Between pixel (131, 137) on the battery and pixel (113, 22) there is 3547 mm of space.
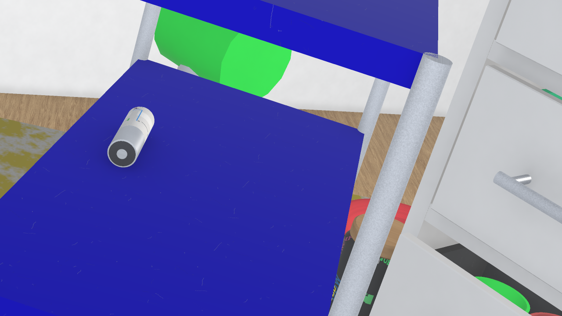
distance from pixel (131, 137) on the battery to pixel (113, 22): 3547 mm.
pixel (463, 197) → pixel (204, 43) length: 409 mm.
